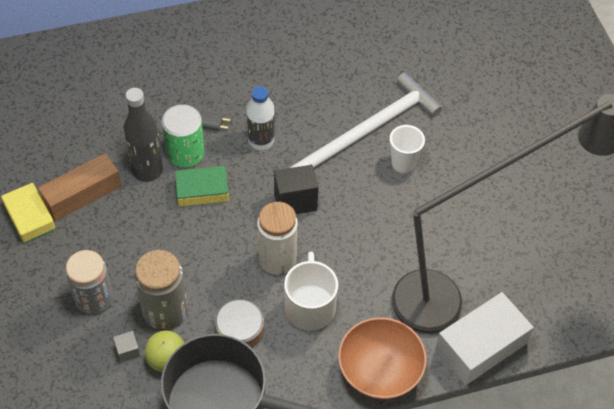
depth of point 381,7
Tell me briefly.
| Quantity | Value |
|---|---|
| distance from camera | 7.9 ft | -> Depth: 7.9 ft.
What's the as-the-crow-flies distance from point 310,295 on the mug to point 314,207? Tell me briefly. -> Straight line: 0.6 ft.
